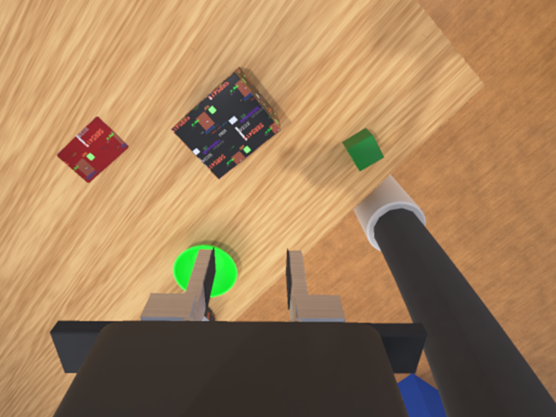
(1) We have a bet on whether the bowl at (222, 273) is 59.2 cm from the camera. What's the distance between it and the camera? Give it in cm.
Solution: 57 cm
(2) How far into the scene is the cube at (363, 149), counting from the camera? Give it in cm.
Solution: 45.3 cm
